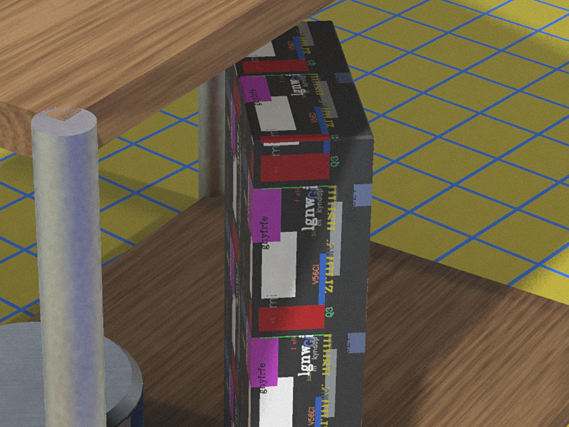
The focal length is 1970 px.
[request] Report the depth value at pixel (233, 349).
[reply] 69.6 centimeters
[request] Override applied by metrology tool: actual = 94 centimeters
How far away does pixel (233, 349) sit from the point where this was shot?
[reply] 94 centimeters
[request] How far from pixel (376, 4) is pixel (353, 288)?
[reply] 77.6 centimeters
